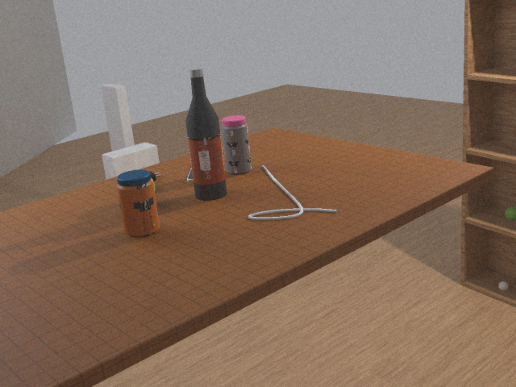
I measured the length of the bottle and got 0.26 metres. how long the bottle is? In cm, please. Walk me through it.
Real size = 26.0 cm (given)
No estimate is needed, so the answer is 26.0 cm.
